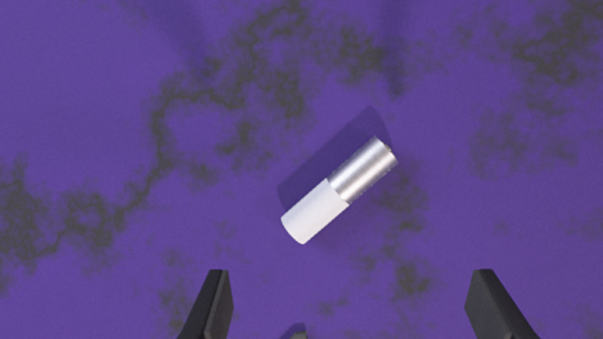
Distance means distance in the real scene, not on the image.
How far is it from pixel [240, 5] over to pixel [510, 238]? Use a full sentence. The segment joining pixel [240, 5] and pixel [510, 238] has a length of 189 millimetres.
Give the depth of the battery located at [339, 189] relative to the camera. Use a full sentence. The distance from the camera to the battery located at [339, 189] is 185 millimetres.
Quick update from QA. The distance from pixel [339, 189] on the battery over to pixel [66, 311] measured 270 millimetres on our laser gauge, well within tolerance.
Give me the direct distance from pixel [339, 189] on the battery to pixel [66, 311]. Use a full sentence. Taking depth into account, pixel [339, 189] on the battery and pixel [66, 311] are 270 millimetres apart.
